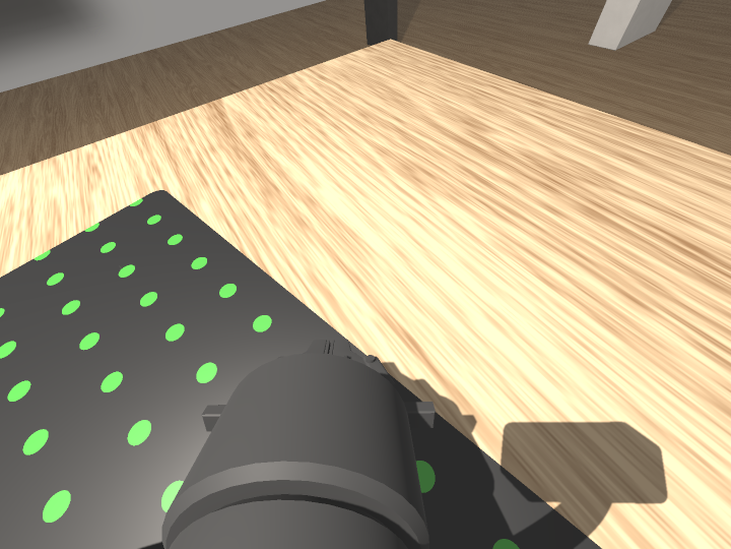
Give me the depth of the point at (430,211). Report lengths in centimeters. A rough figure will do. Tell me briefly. 31 cm or so.
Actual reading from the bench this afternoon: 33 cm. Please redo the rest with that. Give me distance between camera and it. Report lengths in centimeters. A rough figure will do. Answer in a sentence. The stated value is 33 cm.
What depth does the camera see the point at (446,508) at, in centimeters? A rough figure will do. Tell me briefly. Depth: 18 cm.
